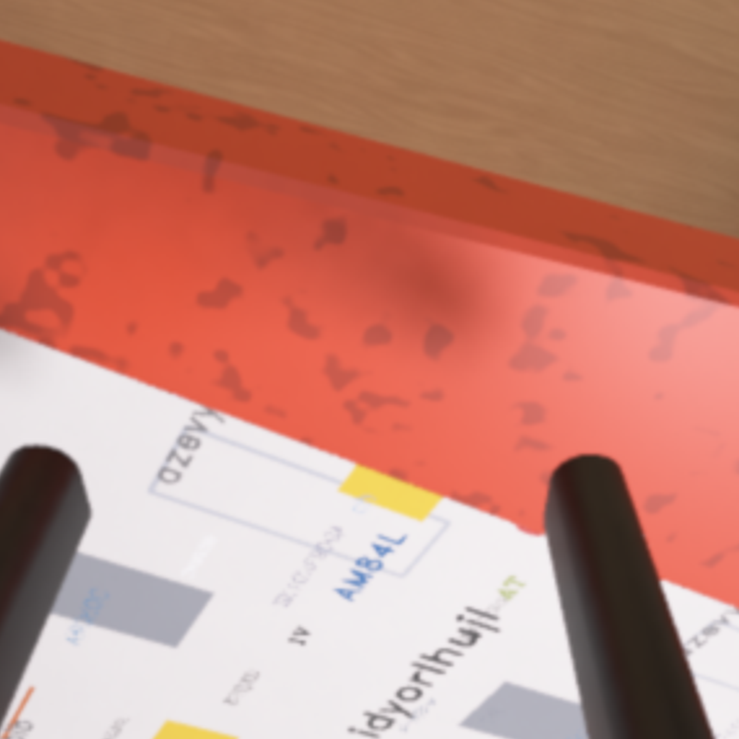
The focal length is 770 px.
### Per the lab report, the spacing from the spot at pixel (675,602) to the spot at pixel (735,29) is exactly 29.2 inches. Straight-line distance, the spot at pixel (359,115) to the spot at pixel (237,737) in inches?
26.6

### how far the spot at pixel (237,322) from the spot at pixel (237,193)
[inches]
0.9

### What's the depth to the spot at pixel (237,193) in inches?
4.5

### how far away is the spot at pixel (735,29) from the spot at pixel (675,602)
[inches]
29.2

